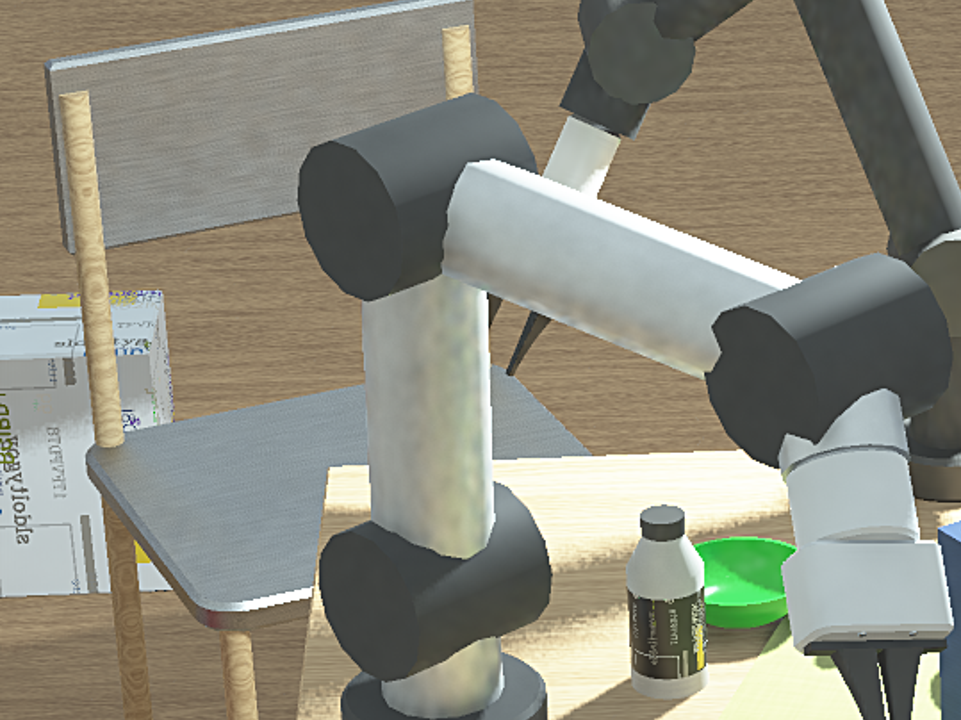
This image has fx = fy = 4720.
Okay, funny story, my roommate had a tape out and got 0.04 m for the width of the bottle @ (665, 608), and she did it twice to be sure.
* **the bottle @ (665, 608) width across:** 0.04 m
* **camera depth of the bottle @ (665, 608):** 2.46 m
